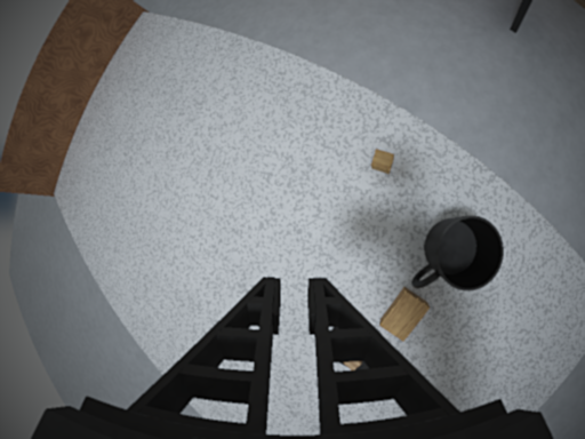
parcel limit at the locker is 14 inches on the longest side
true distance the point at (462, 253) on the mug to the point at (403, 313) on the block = 5 inches
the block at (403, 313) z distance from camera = 14 inches
